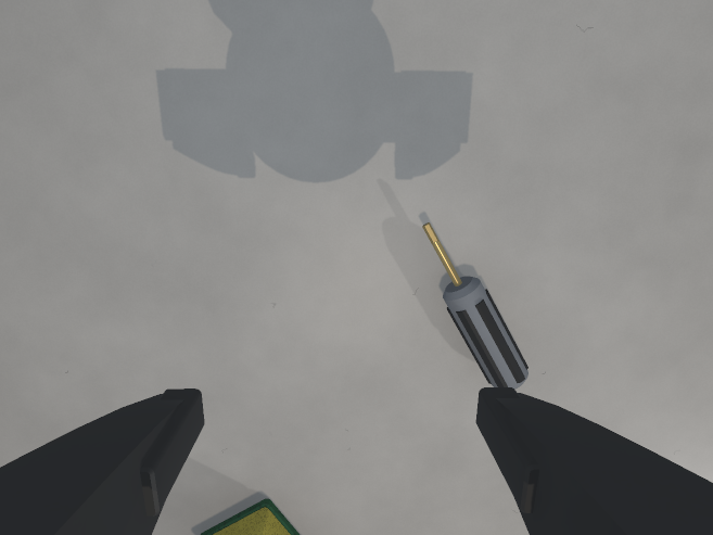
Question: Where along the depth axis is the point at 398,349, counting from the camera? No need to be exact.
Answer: 23 cm

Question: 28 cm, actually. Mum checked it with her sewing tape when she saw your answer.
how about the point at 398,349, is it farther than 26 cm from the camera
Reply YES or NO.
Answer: YES

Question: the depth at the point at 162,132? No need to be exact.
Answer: 24 cm

